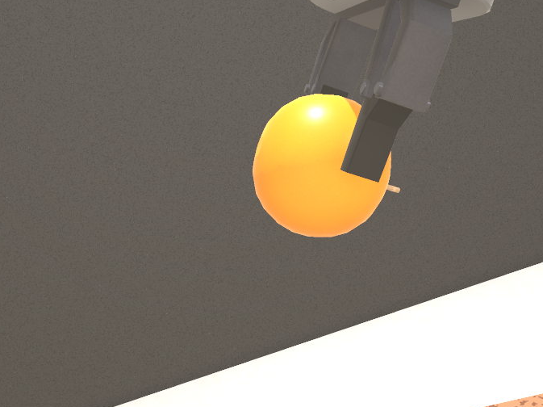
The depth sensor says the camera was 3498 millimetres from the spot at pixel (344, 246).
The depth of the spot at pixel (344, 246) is 3498 millimetres.
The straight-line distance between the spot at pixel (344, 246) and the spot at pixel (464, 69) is 1201 millimetres.
